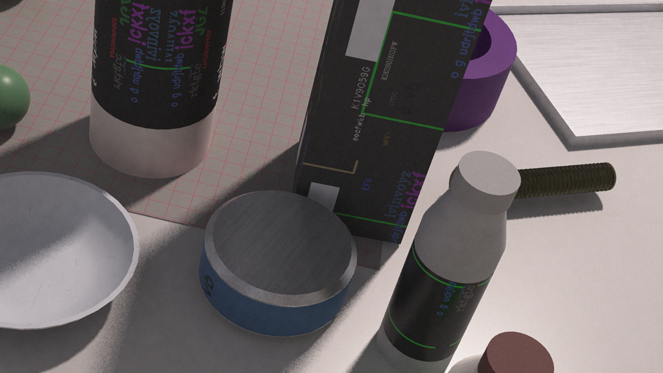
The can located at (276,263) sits 51 cm from the camera.
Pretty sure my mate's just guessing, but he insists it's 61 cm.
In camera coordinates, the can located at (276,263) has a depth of 51 cm.
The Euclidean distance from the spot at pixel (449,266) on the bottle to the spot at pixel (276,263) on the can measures 10 cm.
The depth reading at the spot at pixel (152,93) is 54 cm.
